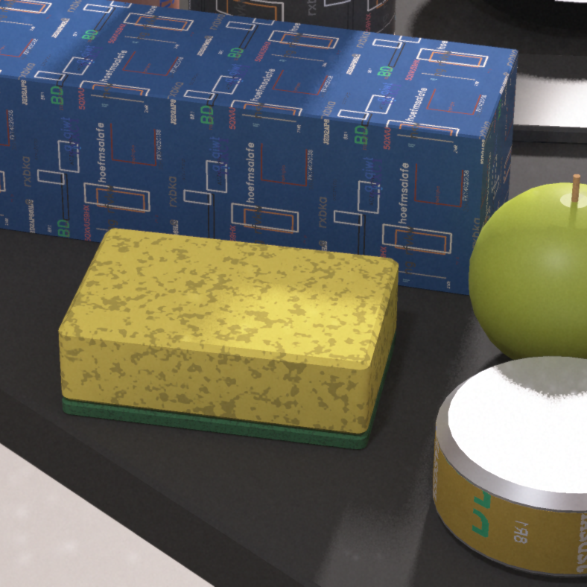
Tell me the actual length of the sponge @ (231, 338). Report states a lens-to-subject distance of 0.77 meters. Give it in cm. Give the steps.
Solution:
Distance ≈ 77.0 cm, as given
Endpoints: (65, 316), (391, 356)
Span in pixels = √((391 - 65)² + (356 - 316)²) = 328 px
Focal length ≈ 2430 px
Actual span = distance · span in pixels / focal length = 77.0 · 328 / 2430 = 10.4 cm
